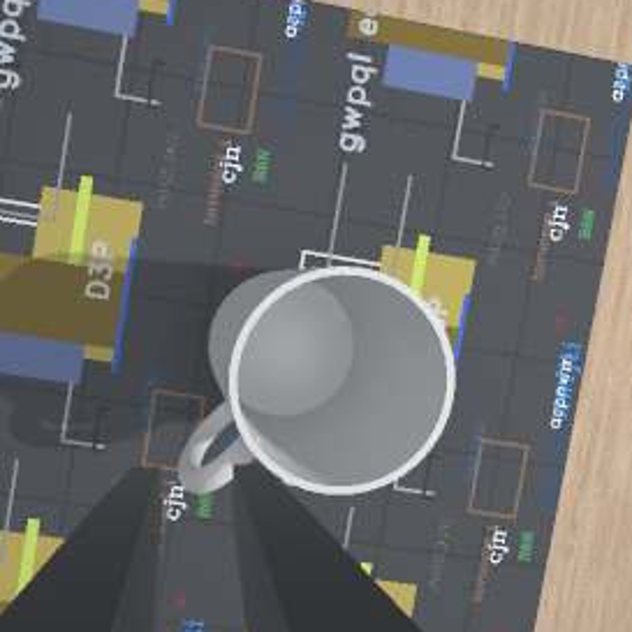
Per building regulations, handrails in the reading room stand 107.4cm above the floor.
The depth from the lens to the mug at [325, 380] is 30.9cm.
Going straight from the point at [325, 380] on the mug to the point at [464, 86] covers 17.9cm.
